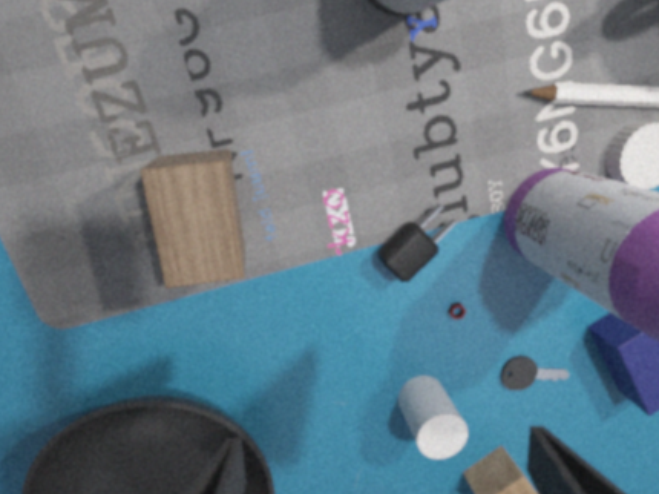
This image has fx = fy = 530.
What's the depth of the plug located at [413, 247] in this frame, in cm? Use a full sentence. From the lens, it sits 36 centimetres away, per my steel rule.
In camera coordinates, the plug located at [413, 247] has a depth of 36 centimetres.
